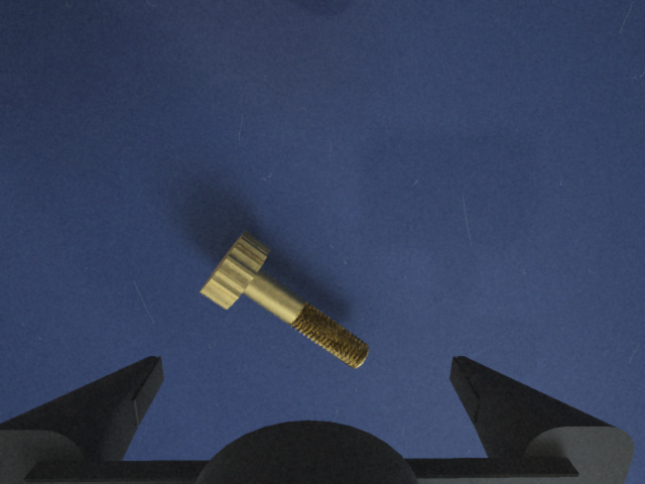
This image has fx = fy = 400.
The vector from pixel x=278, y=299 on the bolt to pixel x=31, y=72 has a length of 16.1 cm.
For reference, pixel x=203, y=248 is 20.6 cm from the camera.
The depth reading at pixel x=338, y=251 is 20.7 cm.
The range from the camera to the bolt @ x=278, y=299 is 18.8 cm.
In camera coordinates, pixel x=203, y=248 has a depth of 20.6 cm.
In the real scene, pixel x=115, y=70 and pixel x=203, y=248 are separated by 8.9 cm, point to point.
